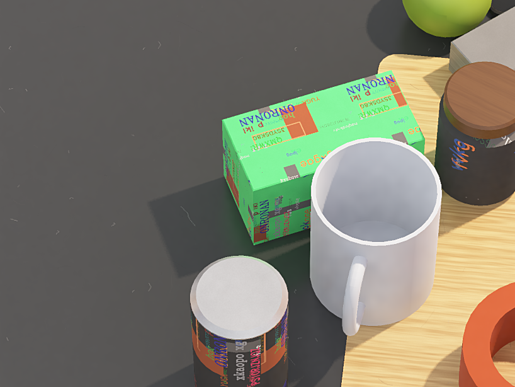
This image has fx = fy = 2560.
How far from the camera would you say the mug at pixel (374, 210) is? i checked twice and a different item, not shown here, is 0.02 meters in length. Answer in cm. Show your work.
True size ≈ 13.8 cm
Edges: (374, 325), (377, 138)
Apparent size = √((377 − 374)² + (325 − 138)²) = 187 px
Depth = focal length × true size ÷ apparent size = 2560 × 13.8 ÷ 187 = 188.9 cm
